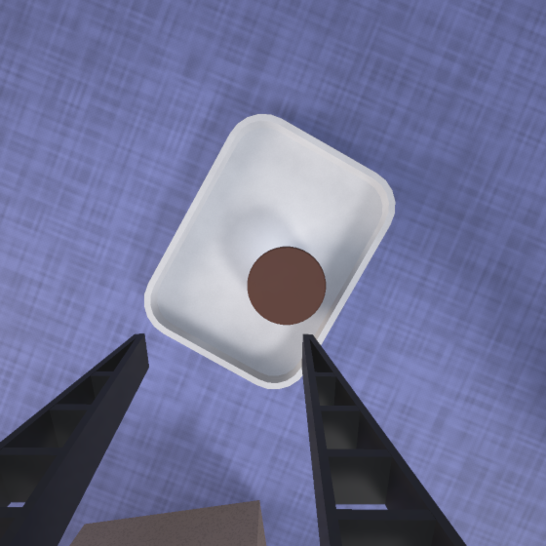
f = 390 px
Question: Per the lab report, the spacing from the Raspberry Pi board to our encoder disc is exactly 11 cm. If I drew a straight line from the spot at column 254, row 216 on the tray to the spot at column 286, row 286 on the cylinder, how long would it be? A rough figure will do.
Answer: 6 cm

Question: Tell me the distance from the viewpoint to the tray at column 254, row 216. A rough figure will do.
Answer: 30 cm

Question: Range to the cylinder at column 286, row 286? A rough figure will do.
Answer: 27 cm

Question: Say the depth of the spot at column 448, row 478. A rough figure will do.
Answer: 31 cm

